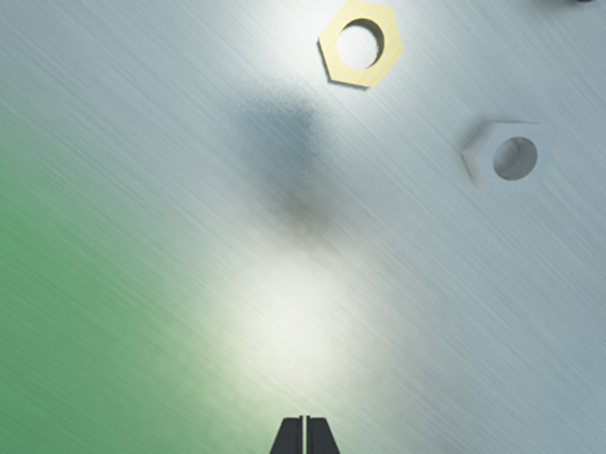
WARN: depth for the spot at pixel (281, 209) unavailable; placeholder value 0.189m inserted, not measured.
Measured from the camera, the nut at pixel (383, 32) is 0.14m away.
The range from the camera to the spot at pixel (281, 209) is 0.174m.
